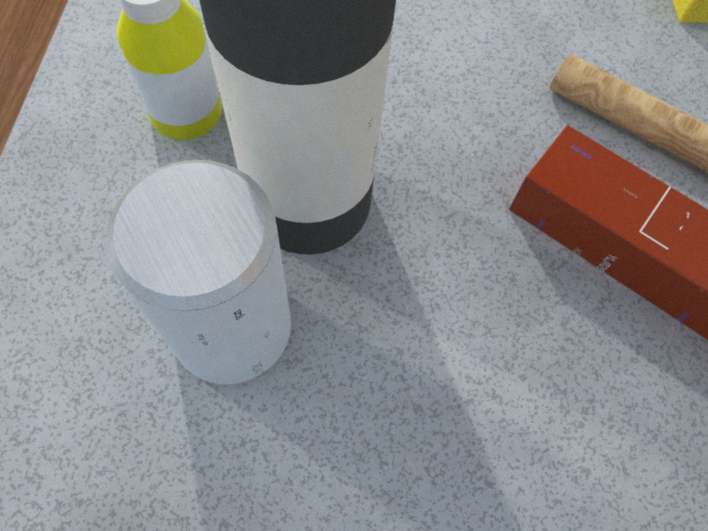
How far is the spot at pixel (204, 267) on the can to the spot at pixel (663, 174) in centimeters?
31 cm
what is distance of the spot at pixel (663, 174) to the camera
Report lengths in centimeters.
41.2 cm
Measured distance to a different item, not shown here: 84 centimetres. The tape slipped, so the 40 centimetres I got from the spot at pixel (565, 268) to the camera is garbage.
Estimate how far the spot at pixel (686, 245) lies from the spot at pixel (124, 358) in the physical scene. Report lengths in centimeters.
30.8 cm
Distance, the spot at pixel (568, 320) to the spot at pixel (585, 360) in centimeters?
2.4 cm
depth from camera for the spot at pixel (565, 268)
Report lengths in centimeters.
38.2 cm
